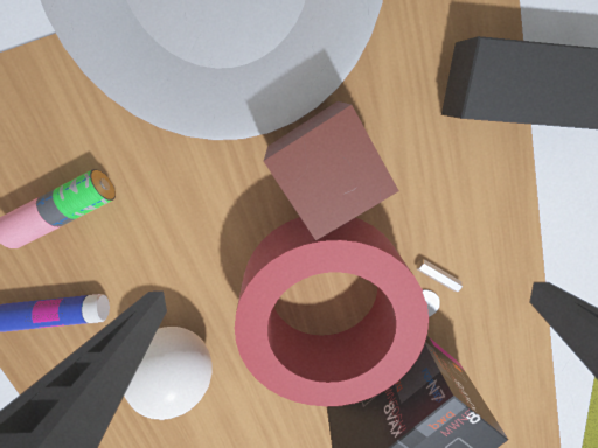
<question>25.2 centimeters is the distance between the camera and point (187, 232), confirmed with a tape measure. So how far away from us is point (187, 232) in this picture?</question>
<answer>25.2 centimeters</answer>
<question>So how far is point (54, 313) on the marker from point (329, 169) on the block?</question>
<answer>approx. 20.2 centimeters</answer>
